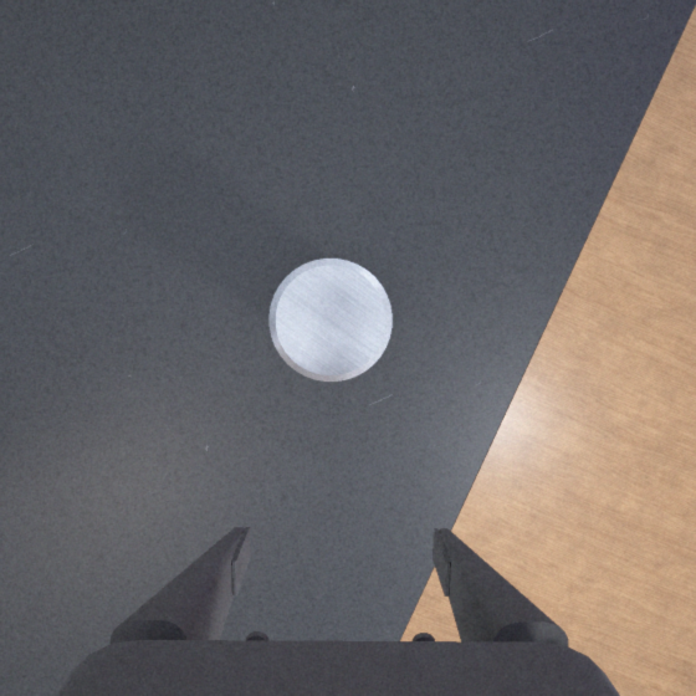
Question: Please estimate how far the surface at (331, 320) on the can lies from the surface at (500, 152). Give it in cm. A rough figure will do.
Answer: Around 22 cm.

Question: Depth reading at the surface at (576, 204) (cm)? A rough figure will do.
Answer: Estimated at 35 cm.

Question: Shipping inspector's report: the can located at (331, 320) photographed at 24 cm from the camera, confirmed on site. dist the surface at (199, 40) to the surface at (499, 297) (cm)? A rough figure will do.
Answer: 31 cm

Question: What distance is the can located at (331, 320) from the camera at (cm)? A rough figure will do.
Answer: You said it's 24 cm.

